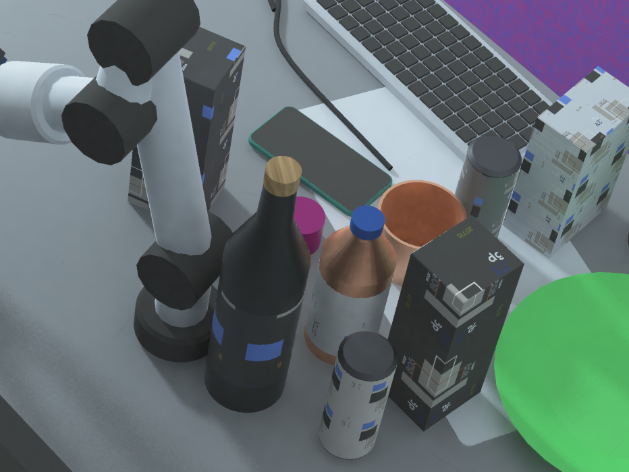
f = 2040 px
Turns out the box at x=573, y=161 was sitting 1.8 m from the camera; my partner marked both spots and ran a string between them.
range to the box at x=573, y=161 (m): 1.8
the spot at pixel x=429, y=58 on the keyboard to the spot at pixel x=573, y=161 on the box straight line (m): 0.27
